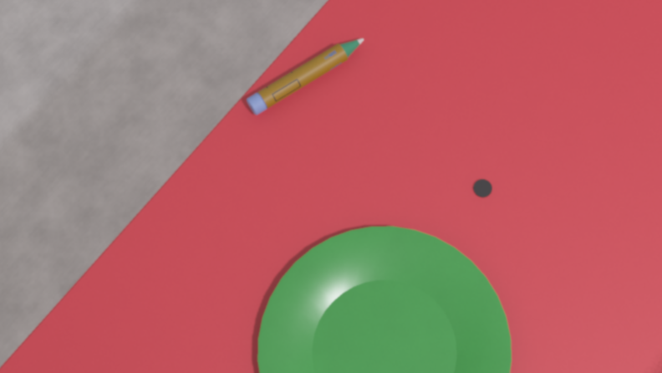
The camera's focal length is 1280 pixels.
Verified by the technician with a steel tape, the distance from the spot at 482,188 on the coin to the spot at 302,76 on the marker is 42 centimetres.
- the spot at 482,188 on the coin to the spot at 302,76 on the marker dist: 42 centimetres.
